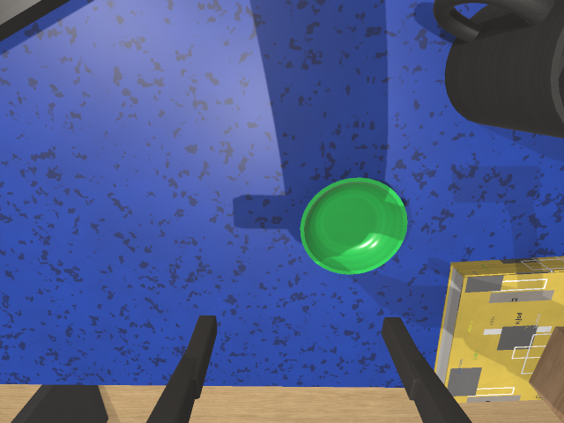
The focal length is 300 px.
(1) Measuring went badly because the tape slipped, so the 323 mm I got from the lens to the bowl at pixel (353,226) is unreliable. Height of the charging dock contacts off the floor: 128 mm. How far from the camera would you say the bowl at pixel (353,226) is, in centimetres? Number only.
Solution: 24.4
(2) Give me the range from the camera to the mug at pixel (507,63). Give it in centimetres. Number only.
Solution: 14.7
